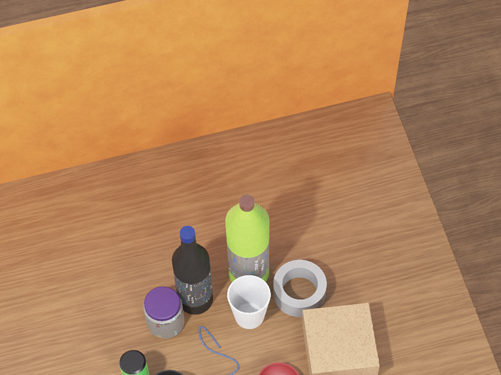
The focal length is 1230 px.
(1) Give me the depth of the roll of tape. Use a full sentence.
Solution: The z-distance from the camera to the roll of tape is 264 cm.
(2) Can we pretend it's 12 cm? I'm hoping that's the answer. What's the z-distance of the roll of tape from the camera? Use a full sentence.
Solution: Seen from the camera, the roll of tape lies at a depth of 264 cm.
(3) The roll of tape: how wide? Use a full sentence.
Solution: The true width of the roll of tape is 11 cm.
